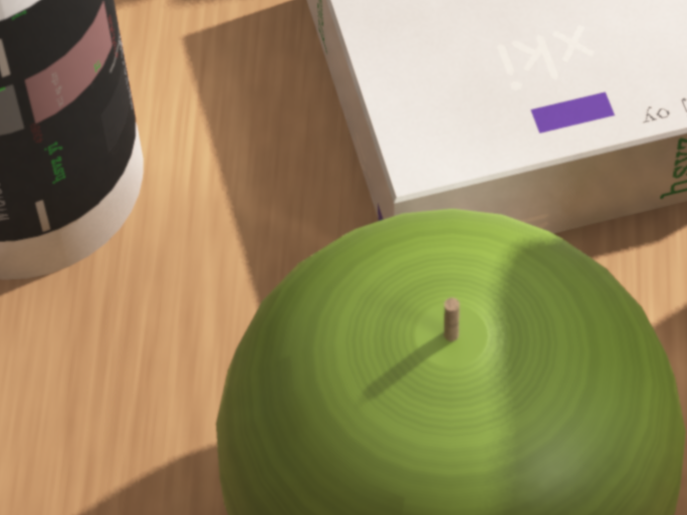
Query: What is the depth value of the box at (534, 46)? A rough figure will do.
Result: 48 cm
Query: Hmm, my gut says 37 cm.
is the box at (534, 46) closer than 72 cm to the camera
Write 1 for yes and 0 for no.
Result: 1
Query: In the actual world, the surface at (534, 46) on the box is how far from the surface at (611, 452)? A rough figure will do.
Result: 12 cm
